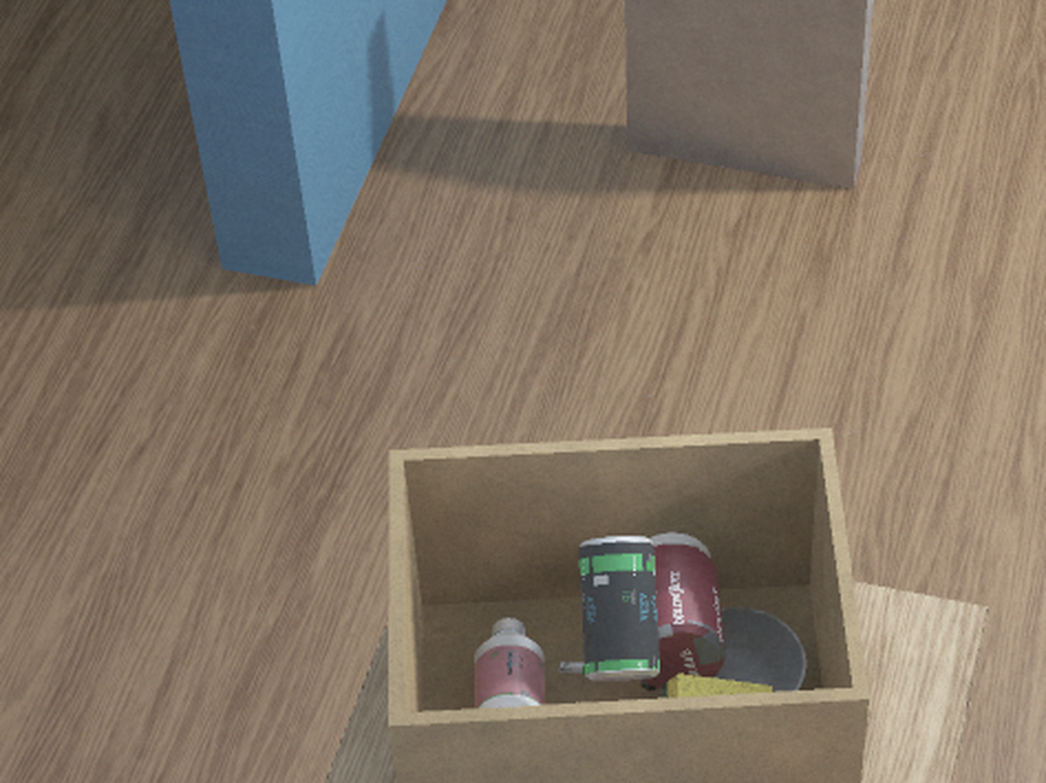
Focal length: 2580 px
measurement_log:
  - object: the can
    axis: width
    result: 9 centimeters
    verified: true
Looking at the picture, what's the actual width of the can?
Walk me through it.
Real size ≈ 9.0 cm (your figure)
So the width is 9.0 cm.
